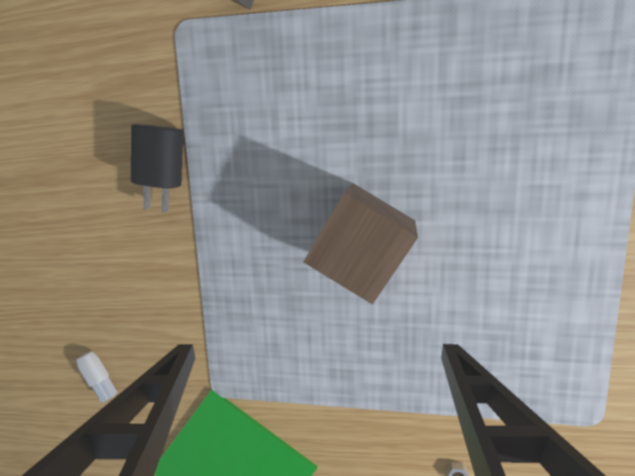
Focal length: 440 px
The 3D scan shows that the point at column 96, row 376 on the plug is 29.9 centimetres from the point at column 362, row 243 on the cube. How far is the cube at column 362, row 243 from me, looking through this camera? 29.7 centimetres
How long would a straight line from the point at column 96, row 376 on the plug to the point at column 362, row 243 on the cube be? 29.9 centimetres
